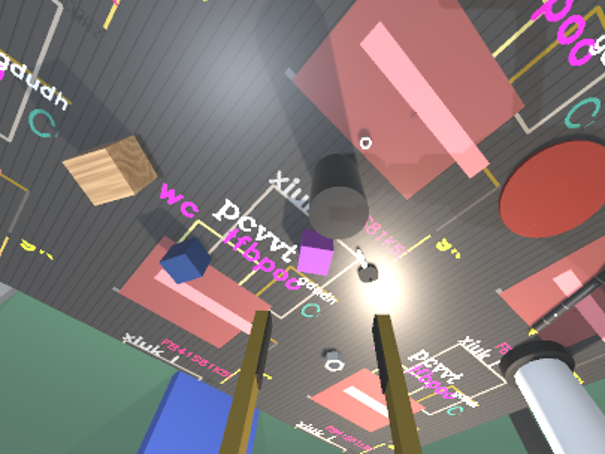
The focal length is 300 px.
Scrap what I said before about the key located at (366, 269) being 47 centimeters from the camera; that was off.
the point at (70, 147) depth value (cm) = 29.4
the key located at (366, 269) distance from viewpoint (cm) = 34.3
